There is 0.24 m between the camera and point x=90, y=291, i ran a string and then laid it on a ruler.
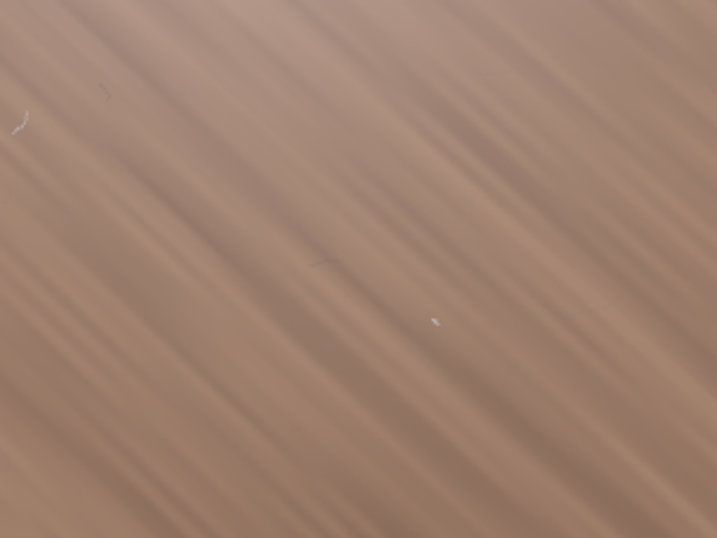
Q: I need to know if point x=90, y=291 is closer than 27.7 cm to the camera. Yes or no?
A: yes
